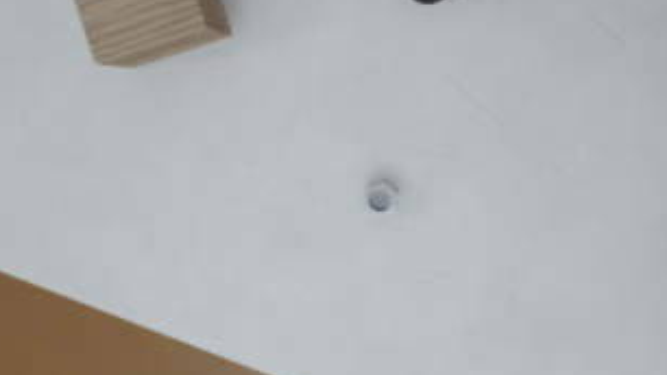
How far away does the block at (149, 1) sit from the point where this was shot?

Its depth is about 29.5 centimetres.

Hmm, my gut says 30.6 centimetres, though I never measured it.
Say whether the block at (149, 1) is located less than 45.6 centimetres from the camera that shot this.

yes

